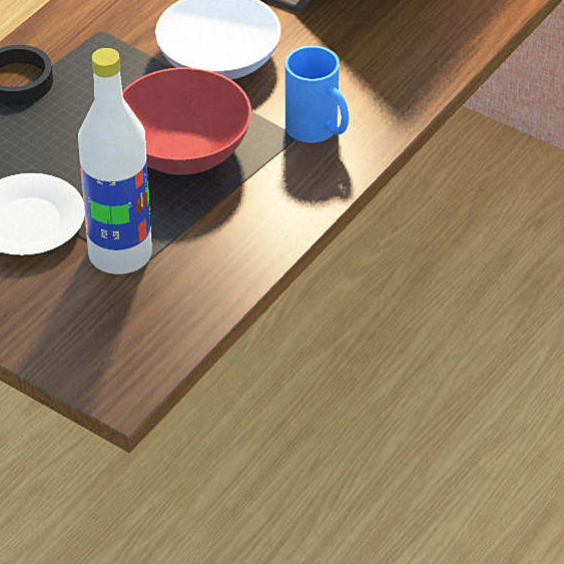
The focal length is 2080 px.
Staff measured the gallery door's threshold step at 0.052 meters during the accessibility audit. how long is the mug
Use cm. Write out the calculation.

Depth ≈ 259.0 cm
Edge pixels: (316, 46), (316, 141)
Size in pixels = 141 - 46 = 95 px
Physical size = depth * size in pixels / focal length = 259.0 * 95 / 2080 = 11.8 cm
